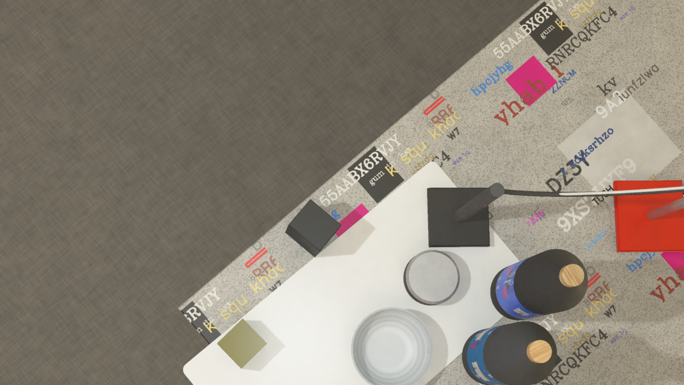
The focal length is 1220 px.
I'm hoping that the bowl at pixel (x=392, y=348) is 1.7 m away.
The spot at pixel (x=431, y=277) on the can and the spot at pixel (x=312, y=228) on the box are 0.2 m apart.
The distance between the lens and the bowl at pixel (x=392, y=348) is 1.9 m.
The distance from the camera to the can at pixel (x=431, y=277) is 1.9 m.
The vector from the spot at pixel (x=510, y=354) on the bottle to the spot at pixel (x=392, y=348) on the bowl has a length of 0.3 m.
